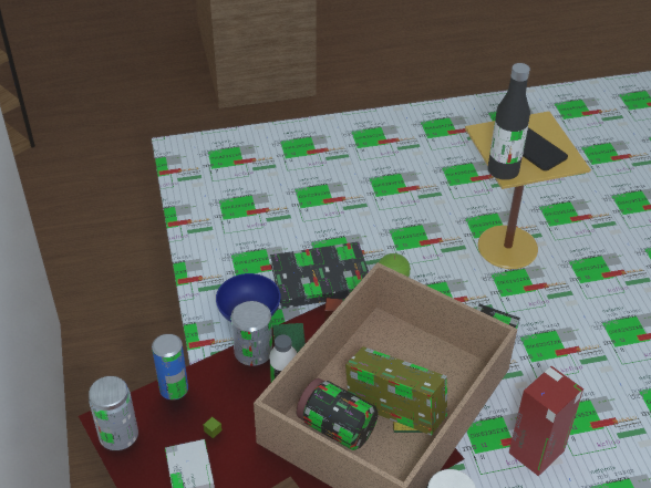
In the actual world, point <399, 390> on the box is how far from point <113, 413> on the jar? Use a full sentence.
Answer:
Measured point to point, point <399, 390> on the box and point <113, 413> on the jar are 0.49 m apart.
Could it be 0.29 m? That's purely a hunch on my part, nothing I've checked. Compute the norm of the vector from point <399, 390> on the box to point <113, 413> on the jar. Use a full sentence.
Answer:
The direct distance between point <399, 390> on the box and point <113, 413> on the jar works out to 0.49 m.
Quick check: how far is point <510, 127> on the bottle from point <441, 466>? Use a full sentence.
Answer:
The Euclidean distance from point <510, 127> on the bottle to point <441, 466> measures 0.61 m.
